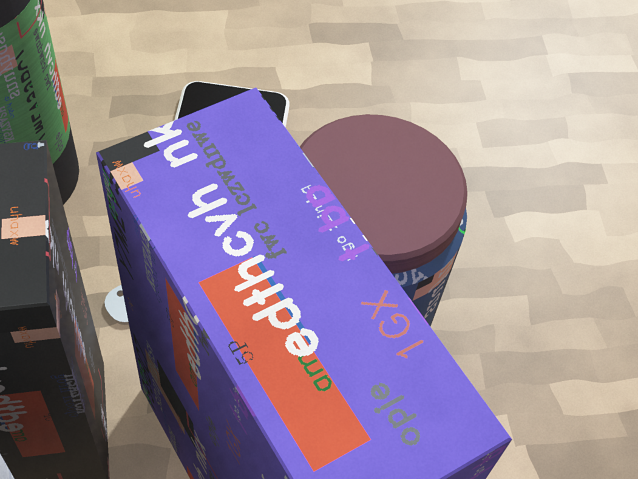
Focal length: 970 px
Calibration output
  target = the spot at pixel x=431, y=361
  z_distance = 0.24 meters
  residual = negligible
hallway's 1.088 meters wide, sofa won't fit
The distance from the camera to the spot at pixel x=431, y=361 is 0.24 meters.
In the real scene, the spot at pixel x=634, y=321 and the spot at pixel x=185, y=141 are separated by 0.253 meters, point to point.
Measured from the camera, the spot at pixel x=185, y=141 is 0.271 meters away.
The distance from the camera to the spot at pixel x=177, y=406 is 0.332 meters.
